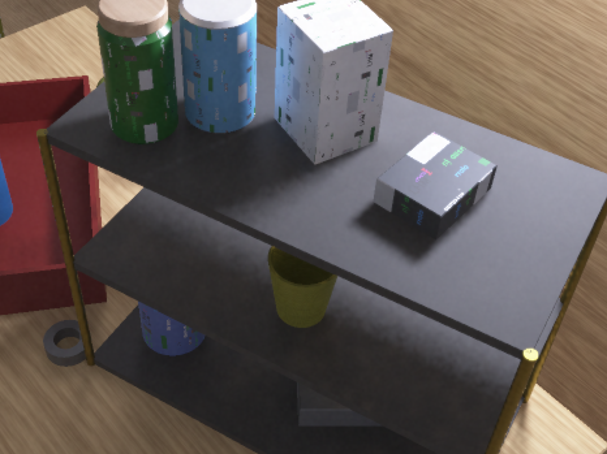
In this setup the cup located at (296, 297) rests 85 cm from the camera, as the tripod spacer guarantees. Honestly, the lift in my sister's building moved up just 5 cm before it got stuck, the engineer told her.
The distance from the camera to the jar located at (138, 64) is 74 cm.
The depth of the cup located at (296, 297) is 85 cm.
